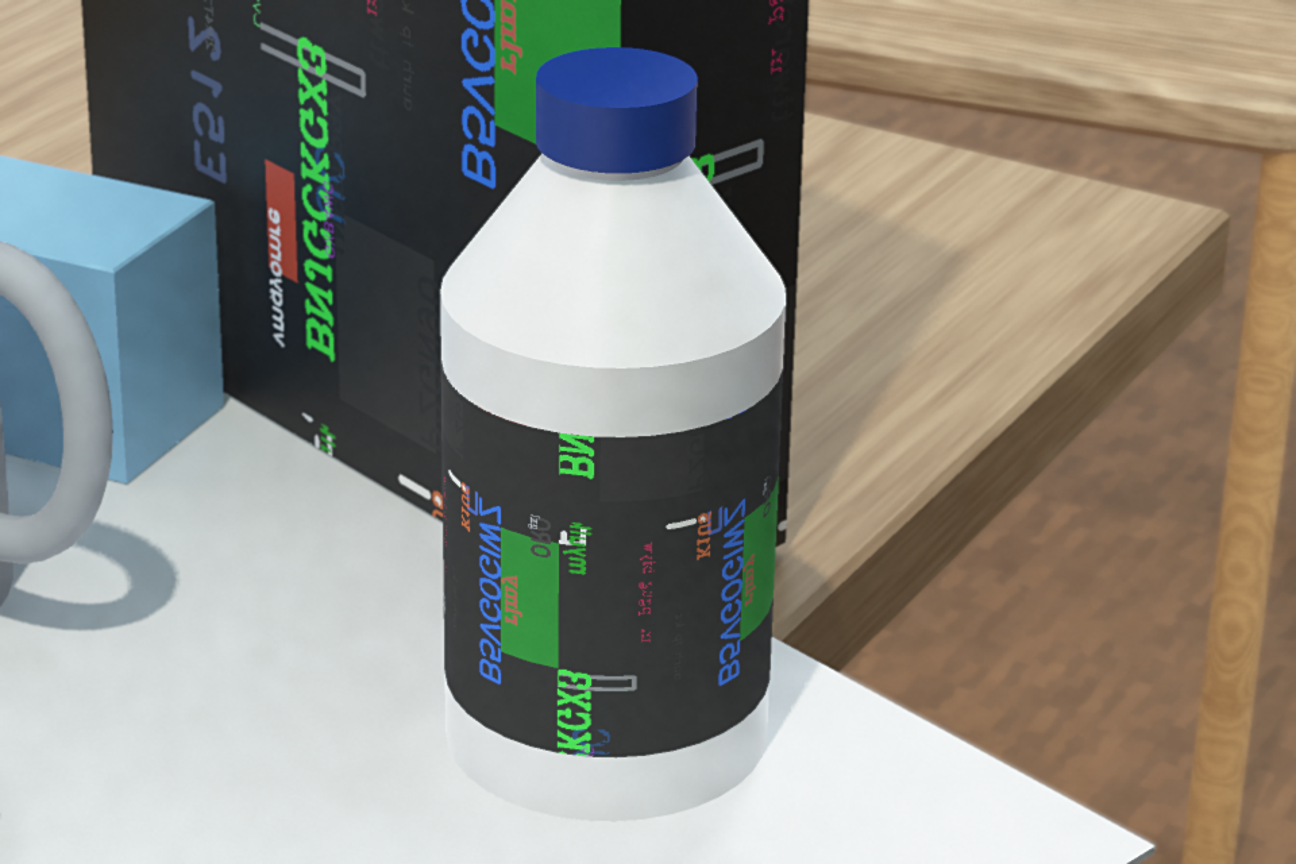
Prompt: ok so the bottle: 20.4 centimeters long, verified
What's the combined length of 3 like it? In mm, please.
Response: That comes to 612 mm.

